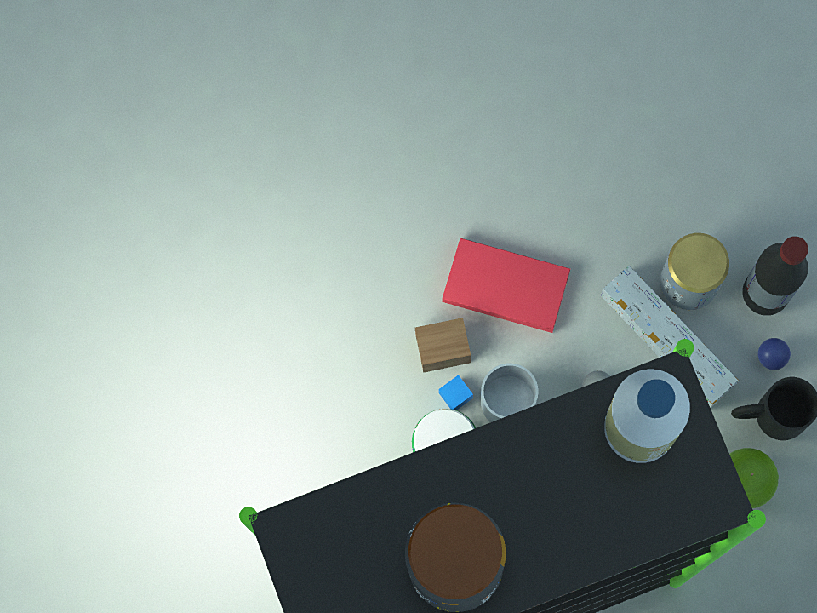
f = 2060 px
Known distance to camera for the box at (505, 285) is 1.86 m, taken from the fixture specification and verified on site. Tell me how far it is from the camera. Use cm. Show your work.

Distance from the camera ~ 186.0 cm, as given
Answer: 186.0 cm
